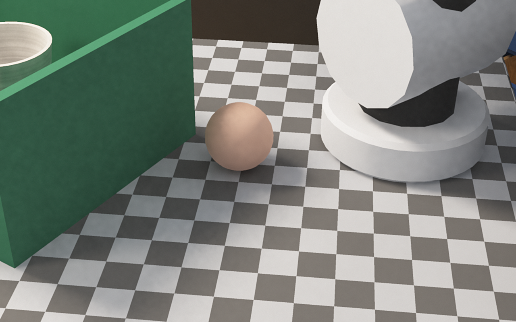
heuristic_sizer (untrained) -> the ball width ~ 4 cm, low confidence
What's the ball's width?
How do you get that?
Distance ≈ 62.4 cm
Edge pixels: (205, 136), (273, 136)
Span in pixels = 273 - 205 = 68 px
Focal length ≈ 840 px
Actual span = distance * span in pixels / focal length = 62.4 * 68 / 840 = 5.1 cm
